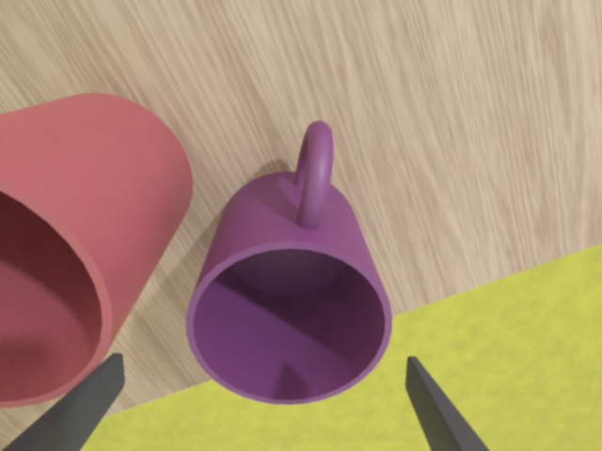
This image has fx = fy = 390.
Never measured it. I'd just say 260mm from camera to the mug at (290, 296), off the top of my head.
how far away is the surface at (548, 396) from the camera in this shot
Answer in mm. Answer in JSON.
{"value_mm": 1442}
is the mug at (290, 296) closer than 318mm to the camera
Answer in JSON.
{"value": true}
